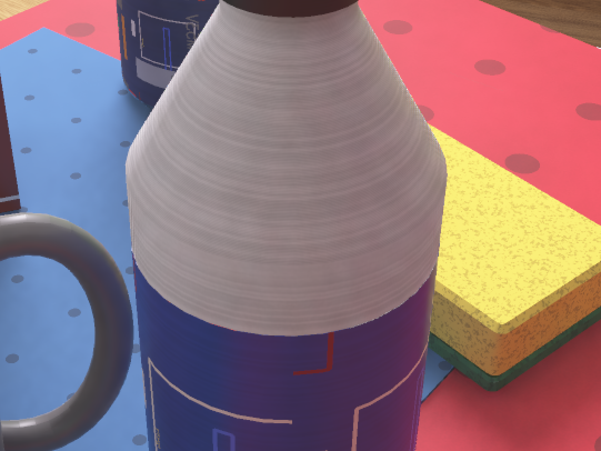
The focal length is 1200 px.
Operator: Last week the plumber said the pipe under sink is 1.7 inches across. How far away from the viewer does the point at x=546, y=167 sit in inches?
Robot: 18.4 inches.
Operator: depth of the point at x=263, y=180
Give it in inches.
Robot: 8.6 inches.
